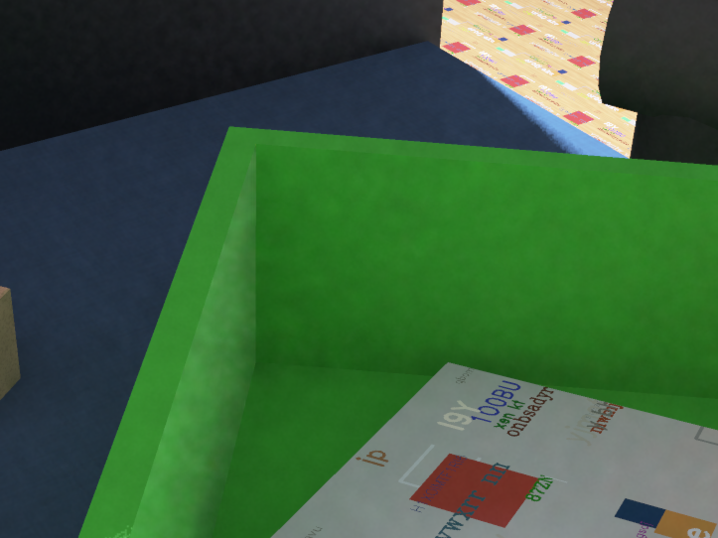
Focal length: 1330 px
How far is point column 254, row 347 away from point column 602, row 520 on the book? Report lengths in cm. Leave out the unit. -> 20.2
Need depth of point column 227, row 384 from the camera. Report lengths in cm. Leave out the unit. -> 54.5
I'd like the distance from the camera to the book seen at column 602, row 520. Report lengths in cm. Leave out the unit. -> 48.7
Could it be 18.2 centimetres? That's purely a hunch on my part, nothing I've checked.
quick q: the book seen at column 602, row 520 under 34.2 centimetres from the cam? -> No
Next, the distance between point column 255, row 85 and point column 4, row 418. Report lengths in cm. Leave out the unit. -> 35.4
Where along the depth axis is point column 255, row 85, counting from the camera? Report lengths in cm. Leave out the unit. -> 88.4
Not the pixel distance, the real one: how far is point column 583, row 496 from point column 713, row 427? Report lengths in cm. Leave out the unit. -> 13
